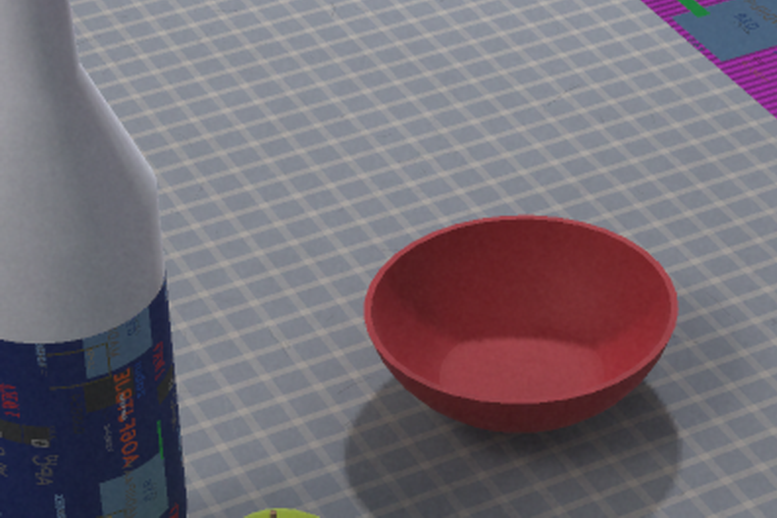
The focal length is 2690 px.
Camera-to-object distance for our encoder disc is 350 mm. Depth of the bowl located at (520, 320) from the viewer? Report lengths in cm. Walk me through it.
Actual size: about 12.8 cm
Edge pixels: (365, 324), (673, 324)
Size in pixels = 673 - 365 = 308 px
Distance = focal length * actual size / size in pixels = 2690 * 12.8 / 308 = 111.8 cm
